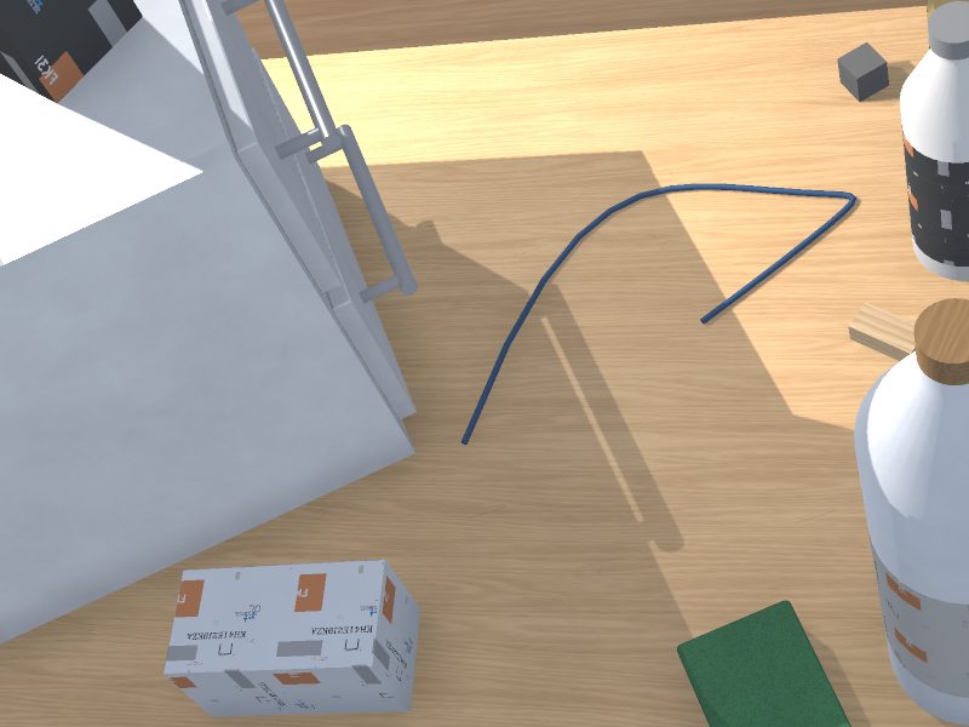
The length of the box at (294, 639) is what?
5.6 inches end to end.
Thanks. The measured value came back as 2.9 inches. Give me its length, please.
2.9 inches.
